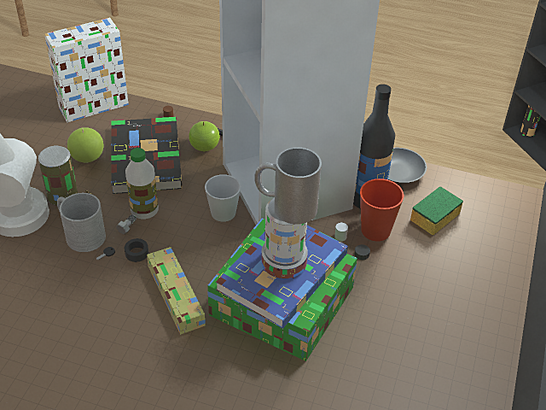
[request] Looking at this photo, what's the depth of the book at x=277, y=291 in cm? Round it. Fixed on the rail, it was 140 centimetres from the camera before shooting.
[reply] 140 centimetres.
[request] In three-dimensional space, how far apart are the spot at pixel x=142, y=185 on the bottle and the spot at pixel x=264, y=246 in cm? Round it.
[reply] About 31 centimetres.
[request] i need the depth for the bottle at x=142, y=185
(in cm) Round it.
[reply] About 160 centimetres.
